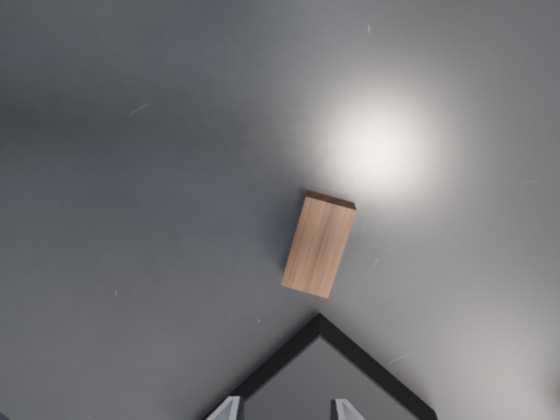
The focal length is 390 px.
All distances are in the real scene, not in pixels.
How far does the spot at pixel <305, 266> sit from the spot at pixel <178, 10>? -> Roughly 13.5 centimeters.
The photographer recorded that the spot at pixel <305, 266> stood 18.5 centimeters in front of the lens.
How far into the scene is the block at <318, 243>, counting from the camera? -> Roughly 18.1 centimeters.
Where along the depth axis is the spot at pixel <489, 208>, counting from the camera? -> Roughly 18.2 centimeters.
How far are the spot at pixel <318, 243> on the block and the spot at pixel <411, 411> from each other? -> Roughly 9.9 centimeters.
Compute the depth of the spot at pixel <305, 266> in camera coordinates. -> 18.5 centimeters.
